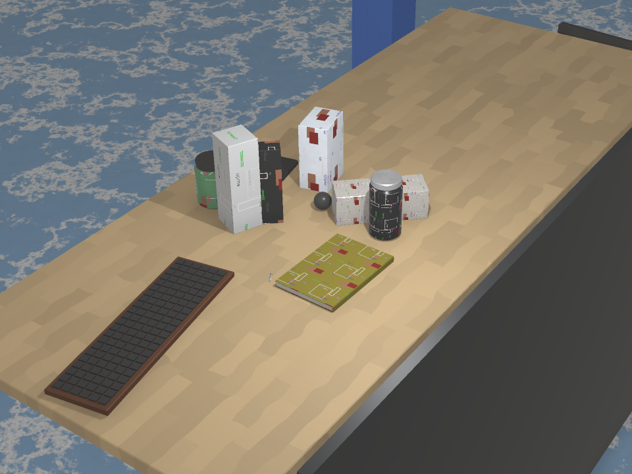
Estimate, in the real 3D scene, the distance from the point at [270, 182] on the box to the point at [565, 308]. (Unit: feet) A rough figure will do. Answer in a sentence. They're about 2 ft apart.
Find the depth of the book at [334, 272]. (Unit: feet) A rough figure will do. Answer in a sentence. The book at [334, 272] sits about 7 ft away.
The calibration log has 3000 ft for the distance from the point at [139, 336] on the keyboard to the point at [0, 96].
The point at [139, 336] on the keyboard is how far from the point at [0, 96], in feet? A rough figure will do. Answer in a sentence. That 3000 ft doesn't fit this picture. I'd estimate 11 ft.
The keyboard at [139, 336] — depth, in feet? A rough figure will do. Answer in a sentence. It's about 6 ft away.
